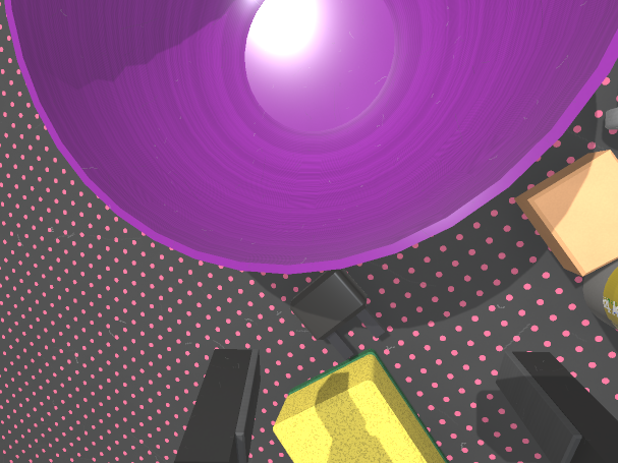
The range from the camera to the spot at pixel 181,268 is 20.9 centimetres.
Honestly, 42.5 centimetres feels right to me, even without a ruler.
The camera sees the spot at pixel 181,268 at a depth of 20.9 centimetres.
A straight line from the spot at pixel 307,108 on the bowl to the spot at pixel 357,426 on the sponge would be 16.4 centimetres long.
